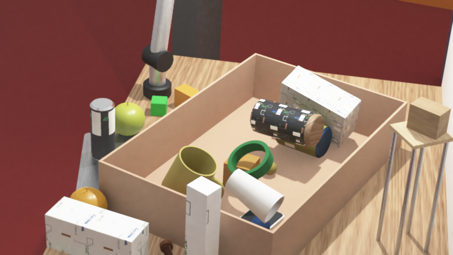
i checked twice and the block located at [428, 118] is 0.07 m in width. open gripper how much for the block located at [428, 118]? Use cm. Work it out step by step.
Actual size ≈ 7.0 cm (your figure)
There's nothing to calculate: the width is 7.0 cm.
